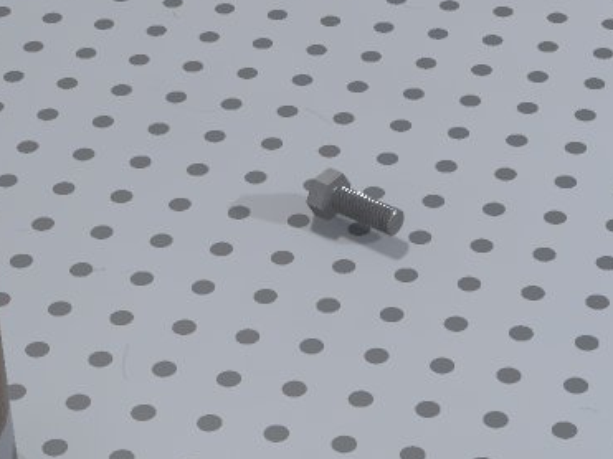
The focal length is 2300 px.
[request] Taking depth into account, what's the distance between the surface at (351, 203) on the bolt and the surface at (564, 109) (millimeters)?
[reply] 87
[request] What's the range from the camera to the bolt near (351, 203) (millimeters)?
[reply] 642
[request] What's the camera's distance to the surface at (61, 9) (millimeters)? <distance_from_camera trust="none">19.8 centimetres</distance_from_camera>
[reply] 745
